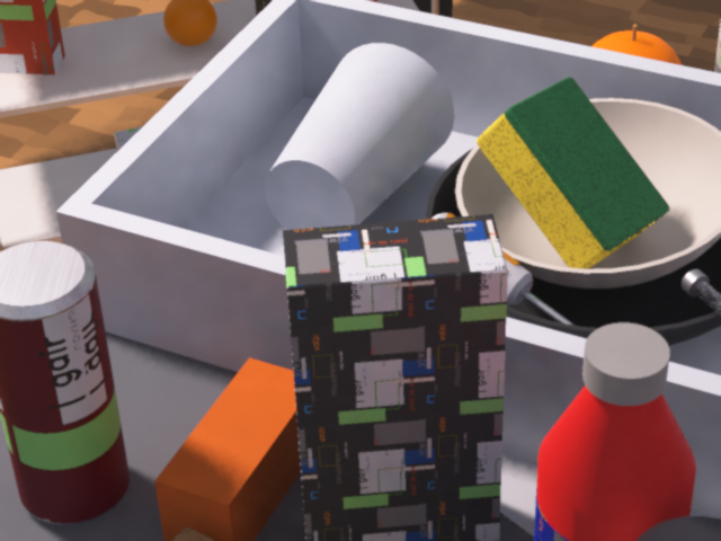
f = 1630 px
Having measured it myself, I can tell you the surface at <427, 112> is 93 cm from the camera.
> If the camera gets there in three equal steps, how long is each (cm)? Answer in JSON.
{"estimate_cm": 31}
